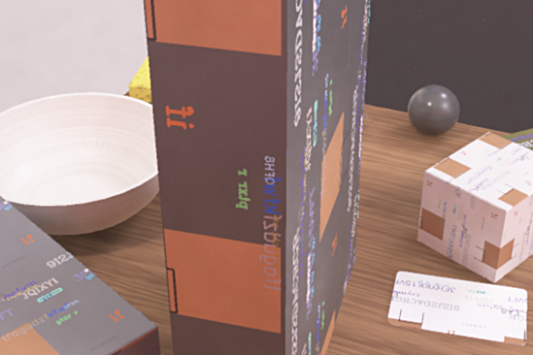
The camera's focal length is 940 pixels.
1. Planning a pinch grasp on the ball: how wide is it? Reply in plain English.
Measured across, the ball comes to 41 mm.
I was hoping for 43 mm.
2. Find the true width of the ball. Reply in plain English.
Measured across, the ball comes to 41 mm.
